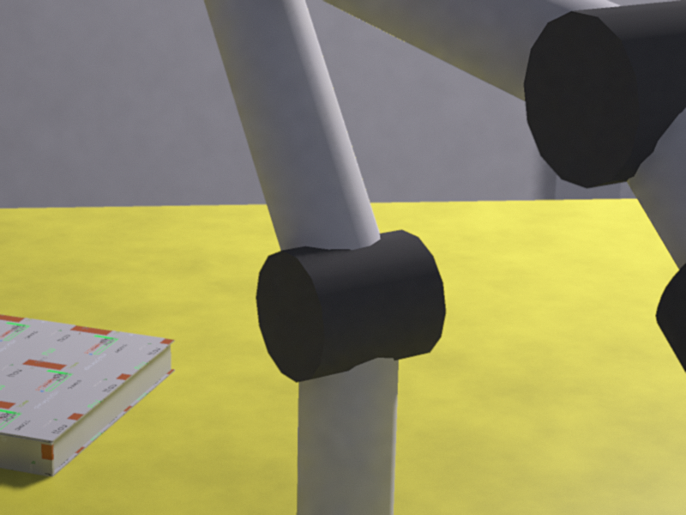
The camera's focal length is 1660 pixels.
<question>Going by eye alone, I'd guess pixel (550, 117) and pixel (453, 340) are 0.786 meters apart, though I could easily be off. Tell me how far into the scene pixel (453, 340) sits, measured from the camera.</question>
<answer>Around 1.112 meters.</answer>
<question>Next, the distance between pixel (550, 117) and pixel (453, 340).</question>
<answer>Around 0.567 meters.</answer>
